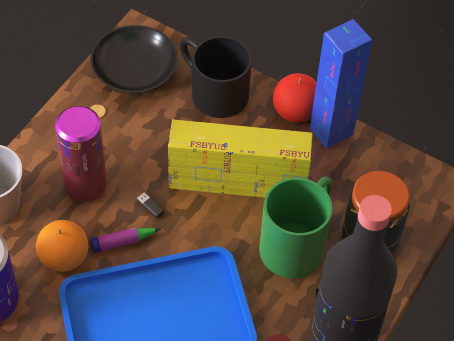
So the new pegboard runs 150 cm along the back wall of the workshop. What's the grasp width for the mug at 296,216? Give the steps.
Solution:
Depth ≈ 135.0 cm
Edges: (261, 222), (328, 229)
Apparent size = √((328 - 261)² + (229 - 222)²) = 67 px
Focal length ≈ 1170 px
Physical size = depth × apparent size / focal length = 135.0 × 67 / 1170 = 7.7 cm
